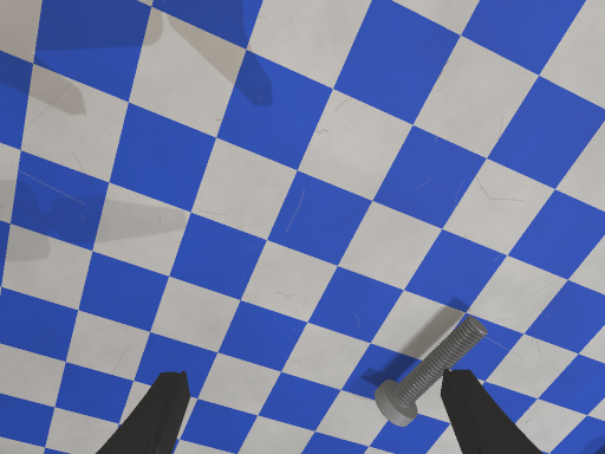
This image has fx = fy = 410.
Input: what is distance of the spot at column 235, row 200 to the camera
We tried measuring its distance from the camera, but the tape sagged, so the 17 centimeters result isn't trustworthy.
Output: The range from the camera to the spot at column 235, row 200 is 23.8 centimeters.
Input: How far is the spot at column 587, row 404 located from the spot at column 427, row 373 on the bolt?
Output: A straight line from the spot at column 427, row 373 on the bolt to the spot at column 587, row 404 would be 14.9 centimeters long.
